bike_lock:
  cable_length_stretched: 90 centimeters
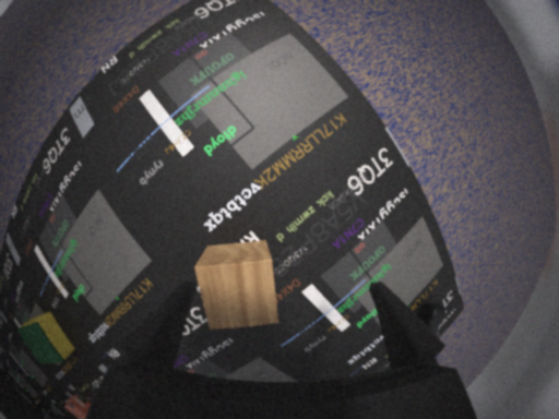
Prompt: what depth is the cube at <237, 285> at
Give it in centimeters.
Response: 12 centimeters.

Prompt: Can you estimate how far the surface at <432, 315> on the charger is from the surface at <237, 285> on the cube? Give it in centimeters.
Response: 22 centimeters.

